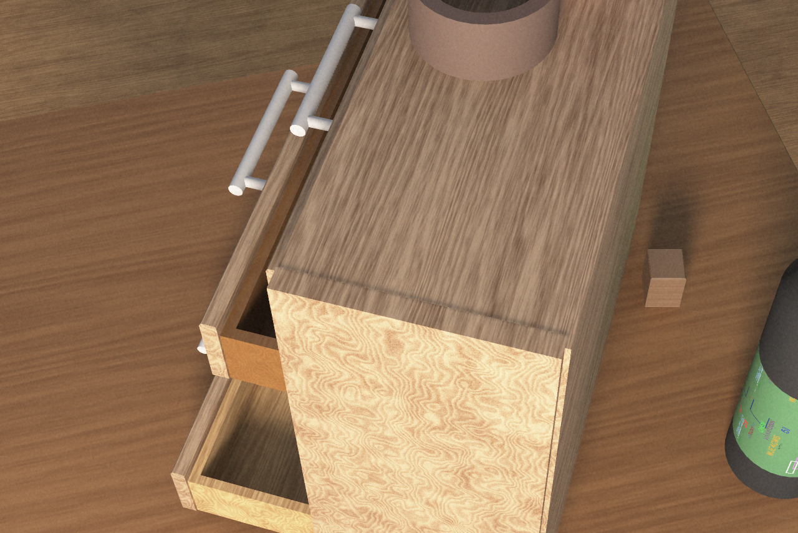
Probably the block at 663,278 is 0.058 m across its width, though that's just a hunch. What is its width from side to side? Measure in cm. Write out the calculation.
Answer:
Depth ≈ 119.7 cm
Endpoints: (642, 278), (686, 278)
Apparent size = 686 − 642 = 44 px
Focal length ≈ 1330 px
True size = depth × apparent size ÷ focal length = 119.7 × 44 ÷ 1330 = 4.0 cm
